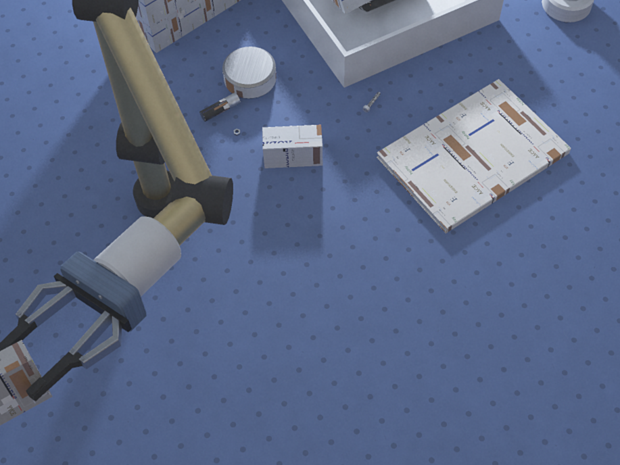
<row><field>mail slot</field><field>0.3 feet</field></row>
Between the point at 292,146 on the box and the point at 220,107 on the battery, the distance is 0.5 feet.
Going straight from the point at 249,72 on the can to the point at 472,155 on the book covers 1.2 feet.
